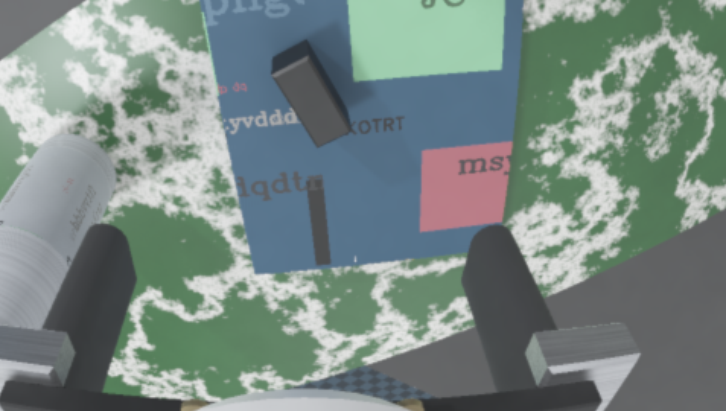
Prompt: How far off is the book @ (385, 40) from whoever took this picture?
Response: 24 cm

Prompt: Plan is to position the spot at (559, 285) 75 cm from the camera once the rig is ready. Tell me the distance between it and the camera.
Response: 38 cm

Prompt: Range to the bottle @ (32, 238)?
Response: 20 cm

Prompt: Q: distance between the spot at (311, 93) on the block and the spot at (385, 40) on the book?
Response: 5 cm

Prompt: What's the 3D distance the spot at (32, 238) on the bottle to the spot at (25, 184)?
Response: 4 cm

